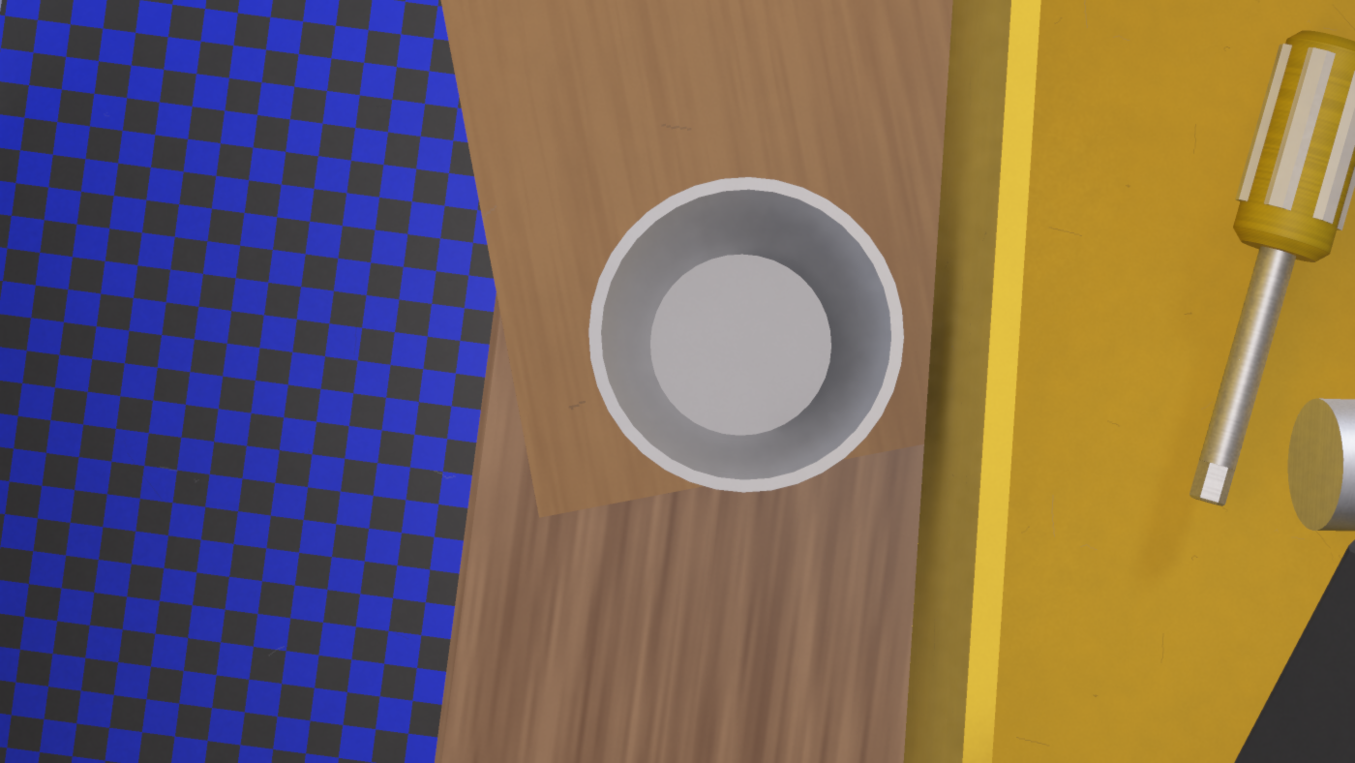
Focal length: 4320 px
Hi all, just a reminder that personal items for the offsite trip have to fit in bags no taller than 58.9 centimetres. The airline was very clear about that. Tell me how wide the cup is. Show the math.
Depth ≈ 105.8 cm
Edges: (605, 264), (886, 404)
Apparent size = √((886 − 605)² + (404 − 264)²) = 314 px
Physical size = depth × apparent size ÷ focal length = 105.8 × 314 ÷ 4320 = 7.7 cm
